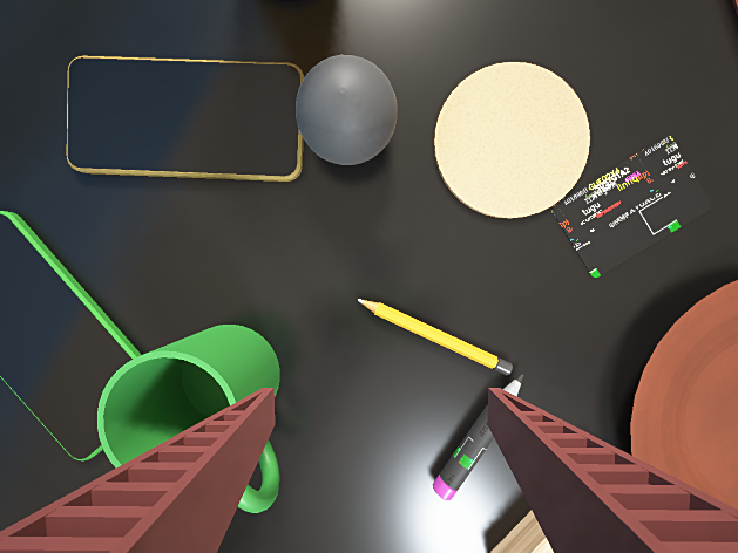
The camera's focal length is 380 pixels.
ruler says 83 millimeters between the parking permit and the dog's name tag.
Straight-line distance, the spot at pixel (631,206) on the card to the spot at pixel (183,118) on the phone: 285 millimeters.
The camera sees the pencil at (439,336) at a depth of 240 millimeters.
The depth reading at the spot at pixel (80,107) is 238 millimeters.
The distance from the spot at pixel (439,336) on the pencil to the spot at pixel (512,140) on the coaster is 131 millimeters.
